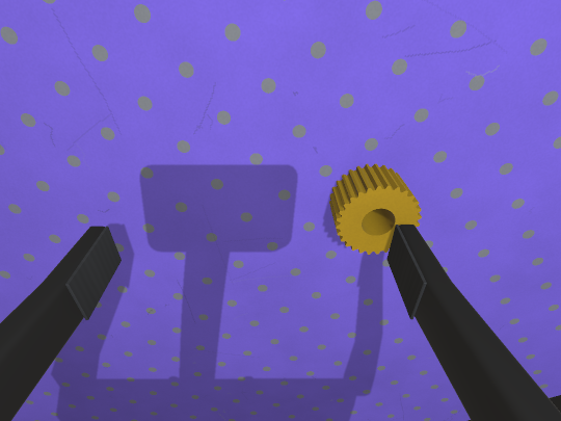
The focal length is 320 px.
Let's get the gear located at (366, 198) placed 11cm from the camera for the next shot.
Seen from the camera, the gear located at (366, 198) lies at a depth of 11.1cm.
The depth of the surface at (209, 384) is 20.8cm.
